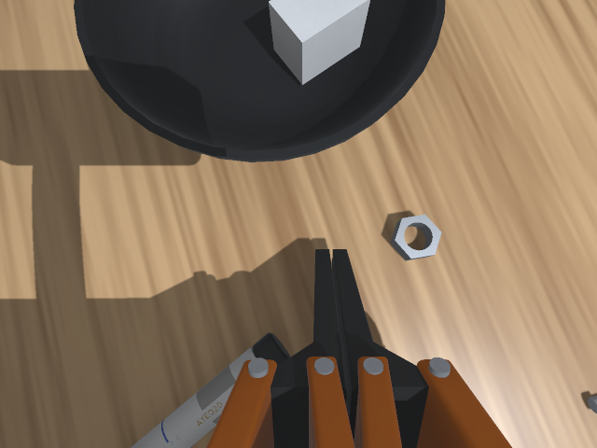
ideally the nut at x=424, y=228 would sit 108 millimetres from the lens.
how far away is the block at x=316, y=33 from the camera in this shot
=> 135 millimetres
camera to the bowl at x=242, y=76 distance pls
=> 165 millimetres
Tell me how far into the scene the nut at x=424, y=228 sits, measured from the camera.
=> 150 millimetres
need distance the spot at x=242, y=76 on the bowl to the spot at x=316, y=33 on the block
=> 44 millimetres
